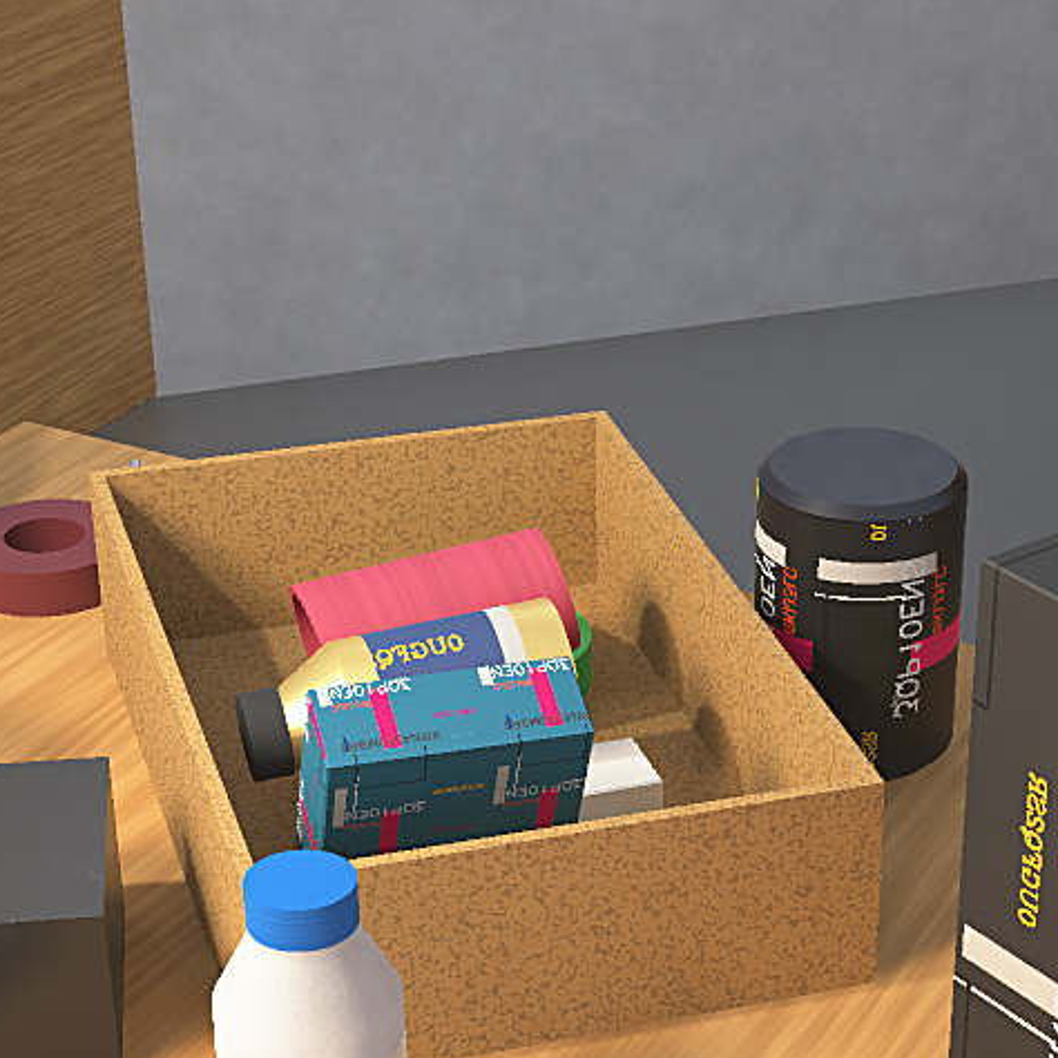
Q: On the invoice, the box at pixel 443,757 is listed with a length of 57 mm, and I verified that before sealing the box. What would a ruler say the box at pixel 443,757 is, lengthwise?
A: The overall length of the box at pixel 443,757 works out to 57 mm.
